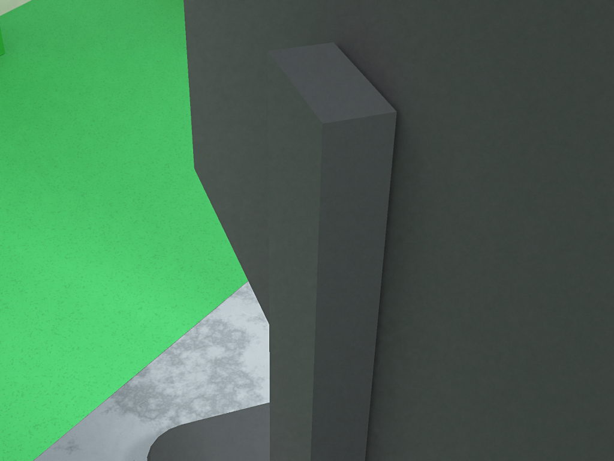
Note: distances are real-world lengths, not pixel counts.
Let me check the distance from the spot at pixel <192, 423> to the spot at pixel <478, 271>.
Approx. 31.7 cm.
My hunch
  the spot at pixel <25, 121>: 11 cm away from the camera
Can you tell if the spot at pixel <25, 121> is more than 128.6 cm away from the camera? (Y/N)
Y.
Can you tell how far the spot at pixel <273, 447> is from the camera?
Approx. 42.8 cm.
